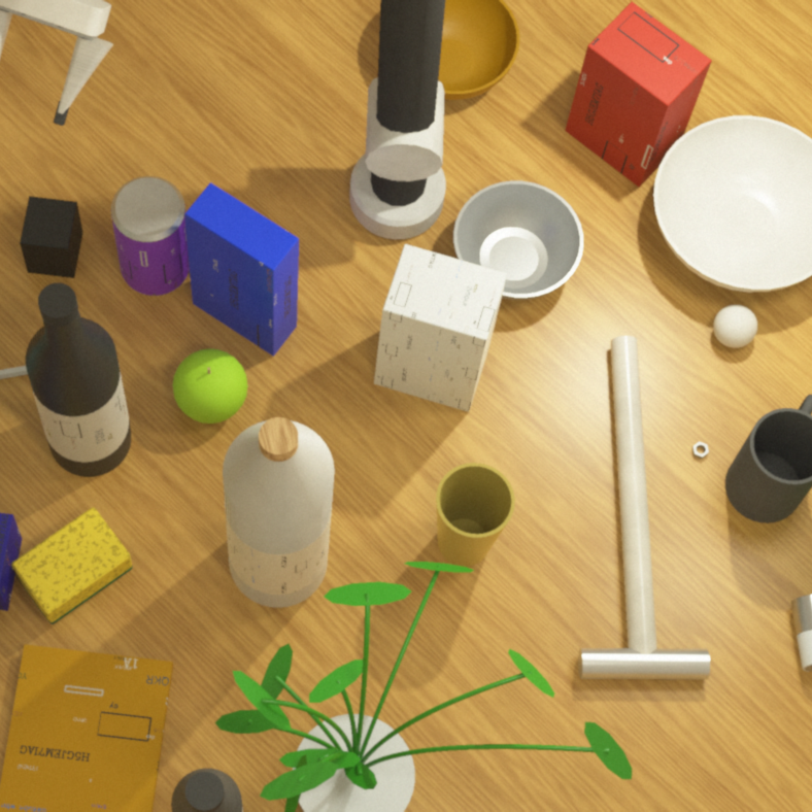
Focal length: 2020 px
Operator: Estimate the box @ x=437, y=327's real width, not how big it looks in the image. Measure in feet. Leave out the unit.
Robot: 0.3
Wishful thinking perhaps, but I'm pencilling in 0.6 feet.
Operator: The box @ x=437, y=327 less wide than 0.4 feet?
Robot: Yes.
